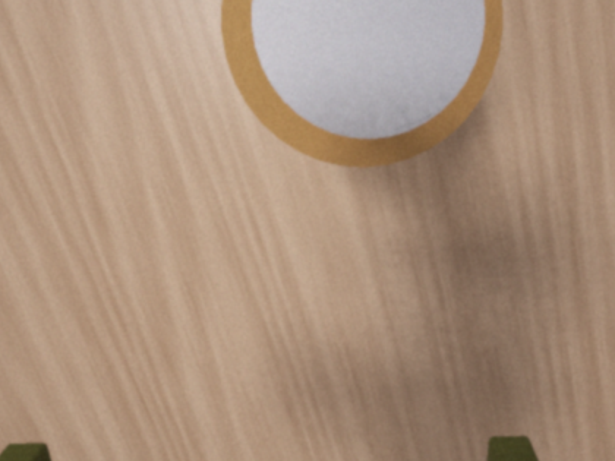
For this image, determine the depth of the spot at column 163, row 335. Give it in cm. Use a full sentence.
In camera coordinates, the spot at column 163, row 335 has a depth of 22.1 cm.
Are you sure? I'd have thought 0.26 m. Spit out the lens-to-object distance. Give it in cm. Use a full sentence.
The spot at column 163, row 335 sits 22.1 cm from the camera.
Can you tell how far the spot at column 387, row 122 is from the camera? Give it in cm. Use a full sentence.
Seen from the camera, the spot at column 387, row 122 lies at a depth of 6.8 cm.
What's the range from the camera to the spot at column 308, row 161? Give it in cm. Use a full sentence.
The depth of the spot at column 308, row 161 is 18.9 cm.
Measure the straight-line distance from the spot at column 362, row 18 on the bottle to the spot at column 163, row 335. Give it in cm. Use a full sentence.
The straight-line distance between the spot at column 362, row 18 on the bottle and the spot at column 163, row 335 is 18.5 cm.
